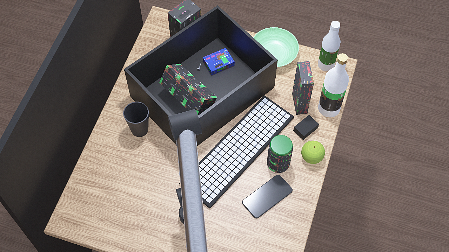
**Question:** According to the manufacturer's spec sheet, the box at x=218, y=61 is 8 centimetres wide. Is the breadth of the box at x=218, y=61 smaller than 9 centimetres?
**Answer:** yes

